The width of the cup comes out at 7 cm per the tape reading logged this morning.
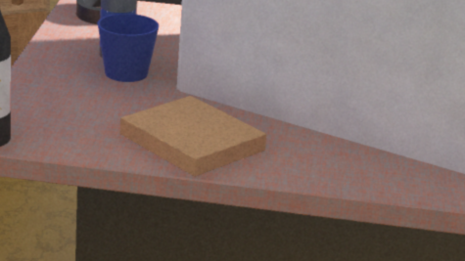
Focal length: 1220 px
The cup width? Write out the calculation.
Physical size ≈ 7.0 cm (as stated)
Answer: 7.0 cm
